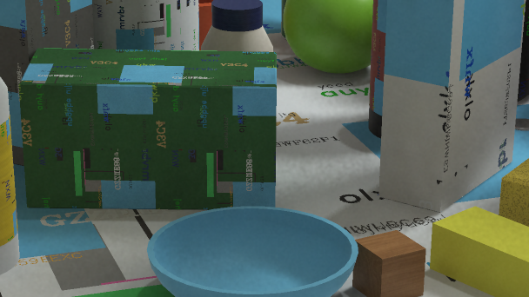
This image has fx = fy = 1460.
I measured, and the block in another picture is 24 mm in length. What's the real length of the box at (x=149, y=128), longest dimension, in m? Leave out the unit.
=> 0.134
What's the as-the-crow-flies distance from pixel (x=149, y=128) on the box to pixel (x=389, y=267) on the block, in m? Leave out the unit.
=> 0.168
